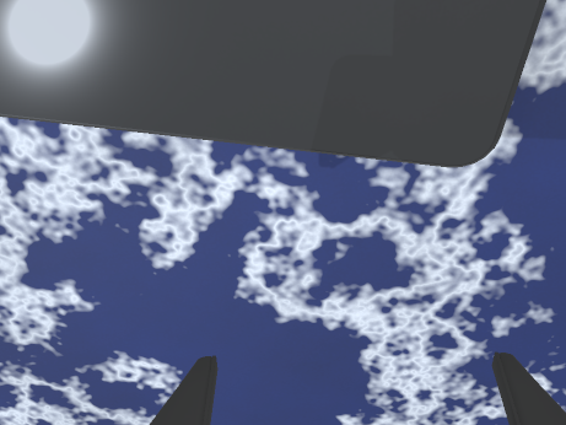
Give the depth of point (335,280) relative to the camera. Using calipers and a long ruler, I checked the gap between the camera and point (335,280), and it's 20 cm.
No need to estimate: it's 20 cm.
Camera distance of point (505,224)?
18.2 cm.
